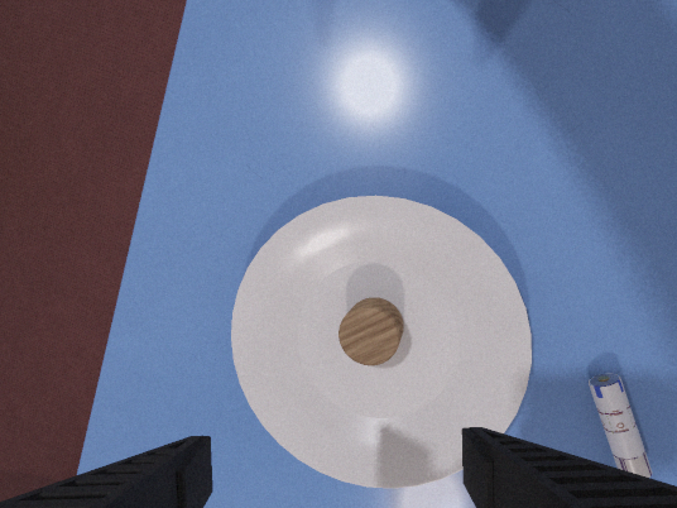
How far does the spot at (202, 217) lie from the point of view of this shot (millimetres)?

343

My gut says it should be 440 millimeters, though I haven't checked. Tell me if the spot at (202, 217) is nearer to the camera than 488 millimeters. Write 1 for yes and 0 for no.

1

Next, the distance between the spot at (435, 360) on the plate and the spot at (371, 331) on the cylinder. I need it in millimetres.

55

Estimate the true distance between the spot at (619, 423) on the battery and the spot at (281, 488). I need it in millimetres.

243

